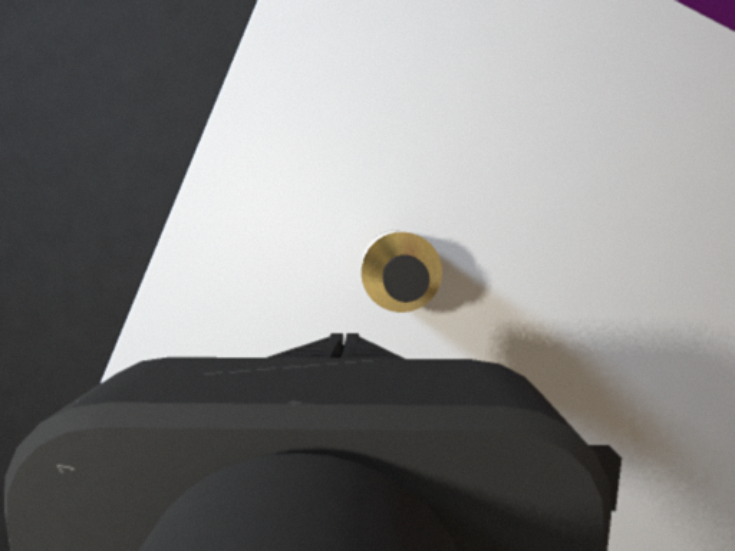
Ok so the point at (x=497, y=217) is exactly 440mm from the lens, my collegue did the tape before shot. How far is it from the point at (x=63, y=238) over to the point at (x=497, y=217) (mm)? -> 1452mm
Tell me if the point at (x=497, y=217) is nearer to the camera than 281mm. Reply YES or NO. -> NO
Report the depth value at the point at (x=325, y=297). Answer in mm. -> 450mm
